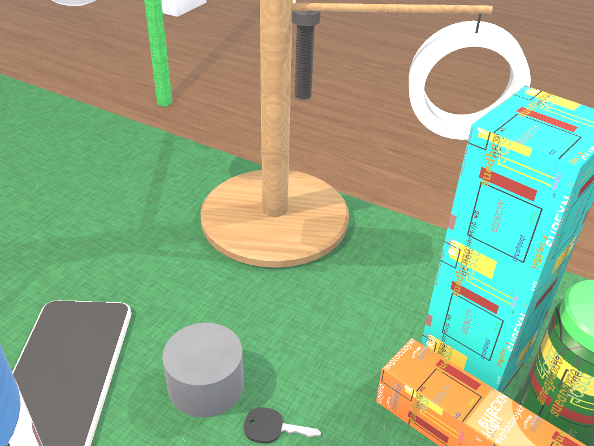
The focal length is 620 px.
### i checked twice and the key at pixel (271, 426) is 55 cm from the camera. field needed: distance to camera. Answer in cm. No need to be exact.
The depth is 55 cm.

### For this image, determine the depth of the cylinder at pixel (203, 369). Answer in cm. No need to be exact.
The depth is 54 cm.

